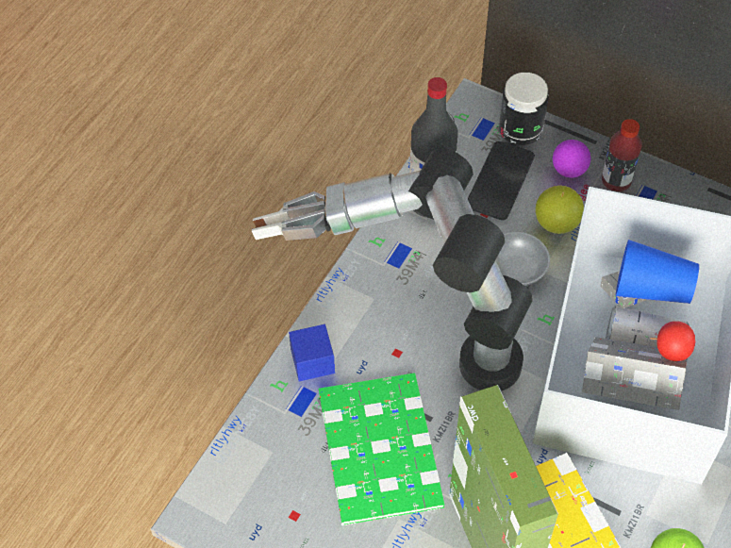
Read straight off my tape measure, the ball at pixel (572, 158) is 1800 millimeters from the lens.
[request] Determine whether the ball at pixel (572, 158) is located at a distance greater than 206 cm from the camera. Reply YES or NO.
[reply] NO
